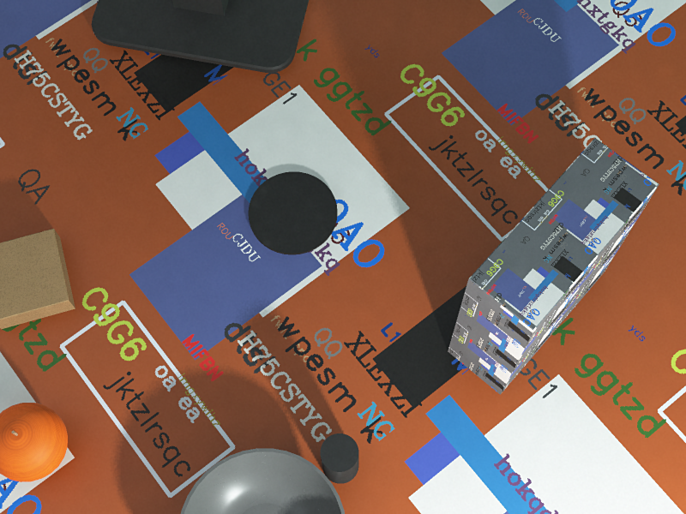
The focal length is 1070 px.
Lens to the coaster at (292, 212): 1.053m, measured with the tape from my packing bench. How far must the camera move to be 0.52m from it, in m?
0.533m.
